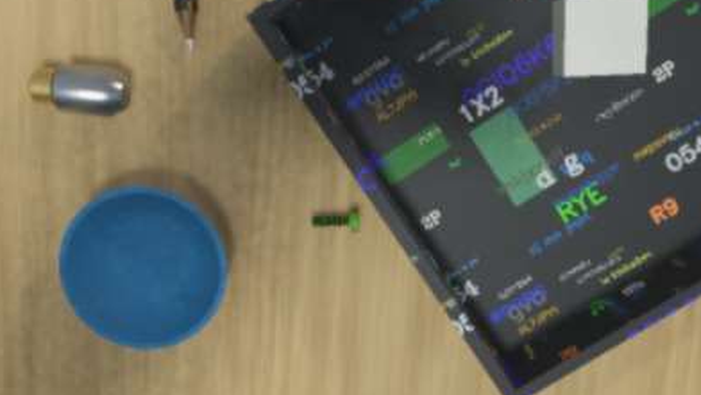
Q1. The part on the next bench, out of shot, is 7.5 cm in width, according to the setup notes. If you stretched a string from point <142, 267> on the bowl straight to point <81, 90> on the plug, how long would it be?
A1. 9.2 cm.

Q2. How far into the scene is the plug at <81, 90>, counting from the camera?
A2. 32.1 cm.

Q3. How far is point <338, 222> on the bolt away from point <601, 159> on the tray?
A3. 12.8 cm.

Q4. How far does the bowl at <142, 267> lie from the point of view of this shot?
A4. 35.7 cm.

